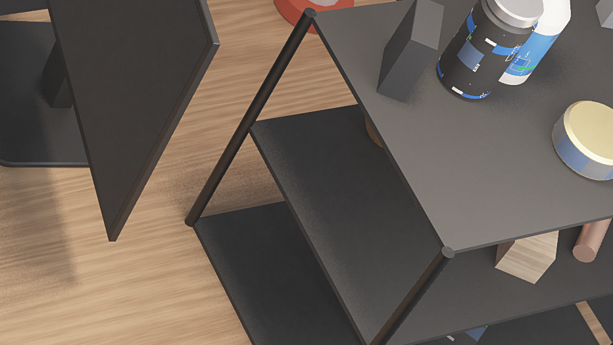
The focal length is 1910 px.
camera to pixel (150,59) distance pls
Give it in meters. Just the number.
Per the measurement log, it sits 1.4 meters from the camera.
1.4
